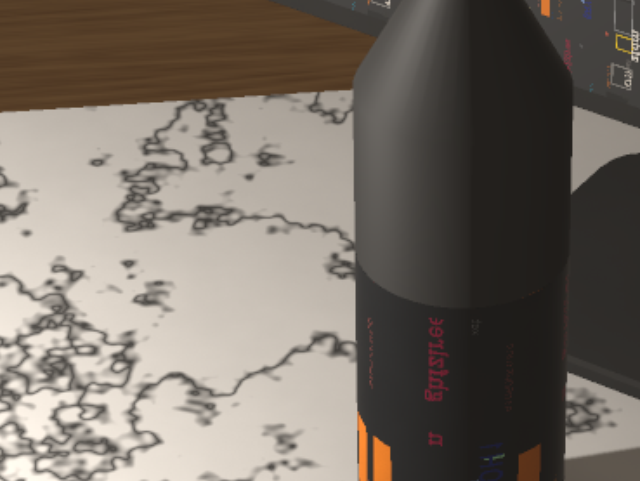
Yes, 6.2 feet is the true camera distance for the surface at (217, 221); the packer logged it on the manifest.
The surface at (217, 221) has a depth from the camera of 6.2 feet.
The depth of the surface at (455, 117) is 5 feet.
